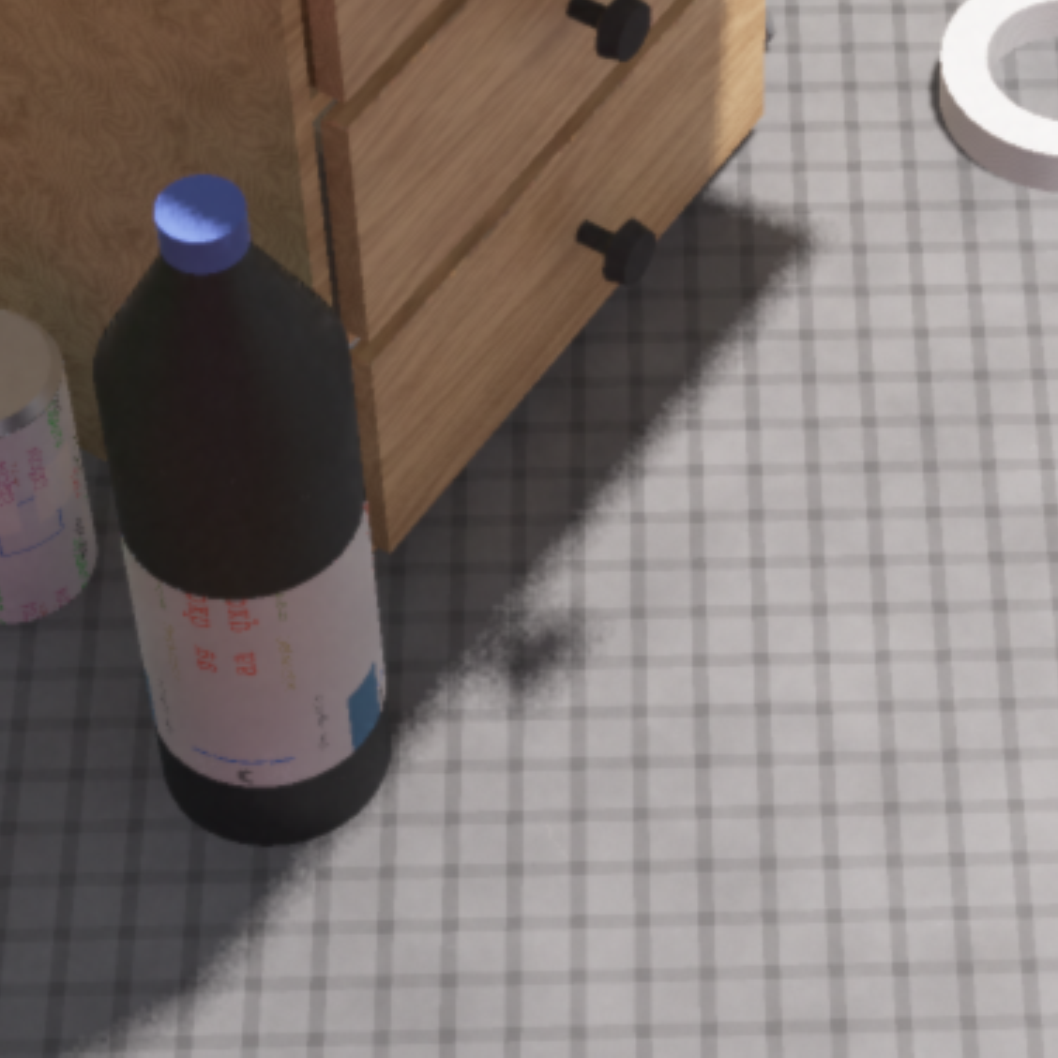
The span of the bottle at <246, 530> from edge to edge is 0.09 m.
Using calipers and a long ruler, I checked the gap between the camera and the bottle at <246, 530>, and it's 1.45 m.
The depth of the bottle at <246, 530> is 1.45 m.
